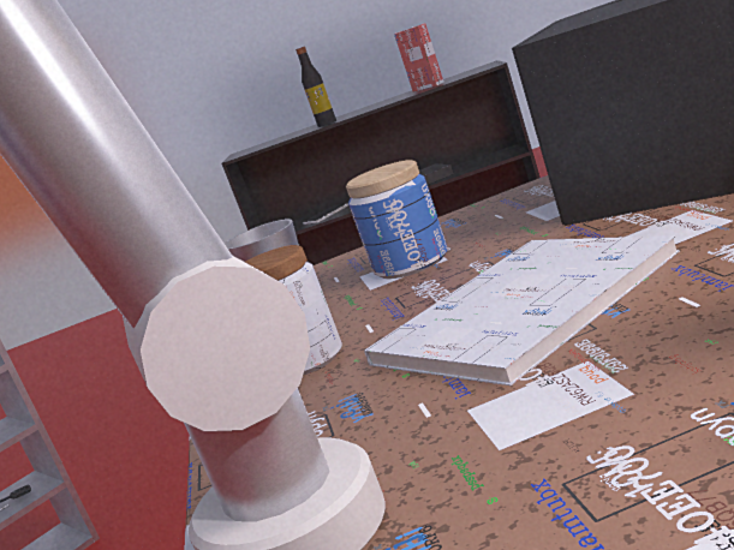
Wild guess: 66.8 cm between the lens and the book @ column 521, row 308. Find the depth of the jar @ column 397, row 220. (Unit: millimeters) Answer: The camera is 895 mm from the jar @ column 397, row 220.
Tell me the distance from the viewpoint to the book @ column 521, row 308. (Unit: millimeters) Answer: 680 mm.
